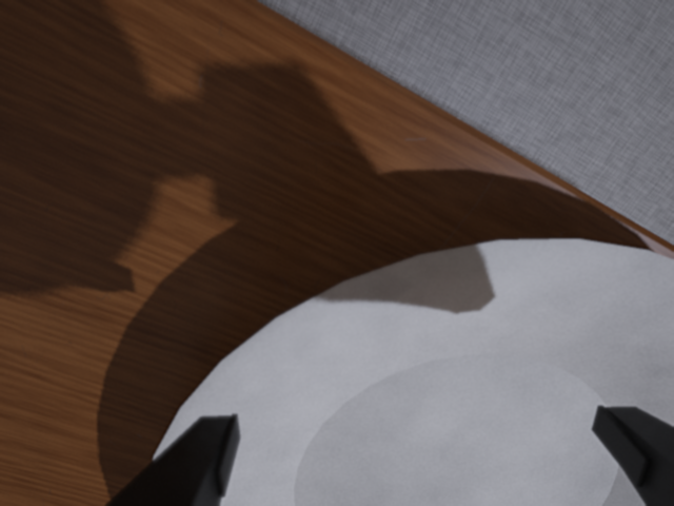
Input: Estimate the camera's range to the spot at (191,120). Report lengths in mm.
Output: About 99 millimeters.
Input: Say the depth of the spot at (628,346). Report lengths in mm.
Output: I'd estimate 119 millimeters.
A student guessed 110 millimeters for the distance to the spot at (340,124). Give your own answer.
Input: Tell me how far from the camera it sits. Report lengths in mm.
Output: It's about 101 millimeters away.
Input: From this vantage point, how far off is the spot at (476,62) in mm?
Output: The spot at (476,62) sits about 873 millimeters away.
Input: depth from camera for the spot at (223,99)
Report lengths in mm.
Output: The depth is 98 millimeters.
